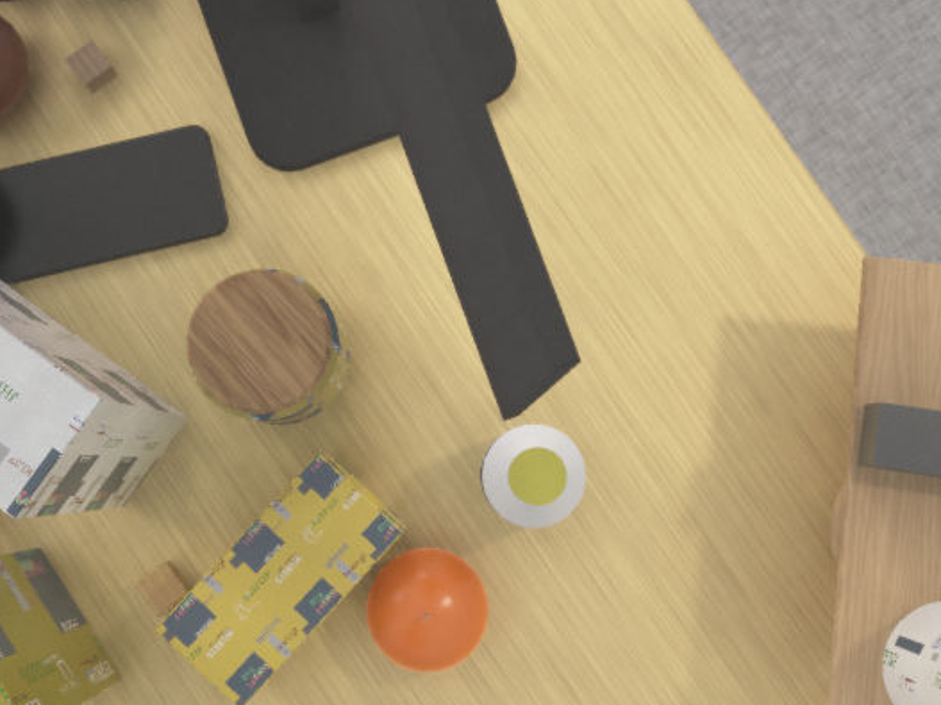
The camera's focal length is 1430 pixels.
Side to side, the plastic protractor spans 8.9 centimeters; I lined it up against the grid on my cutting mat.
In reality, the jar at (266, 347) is 8 centimeters wide.
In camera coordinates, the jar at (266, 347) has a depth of 75 centimeters.
